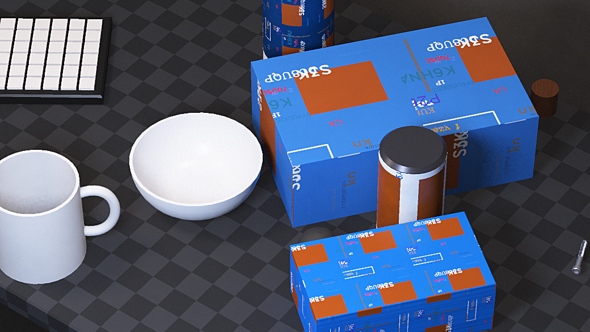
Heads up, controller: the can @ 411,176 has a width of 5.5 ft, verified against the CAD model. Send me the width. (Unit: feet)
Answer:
It looks closer to 0.2 ft, so I'd double-check that 5.5 ft.
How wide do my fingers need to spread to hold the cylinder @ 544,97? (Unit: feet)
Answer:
About 0.1 ft across.
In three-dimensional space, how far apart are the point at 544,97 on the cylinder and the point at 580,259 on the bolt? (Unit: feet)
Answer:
It's about 0.7 ft.
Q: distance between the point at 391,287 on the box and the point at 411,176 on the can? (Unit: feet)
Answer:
Around 0.4 ft, point to point.
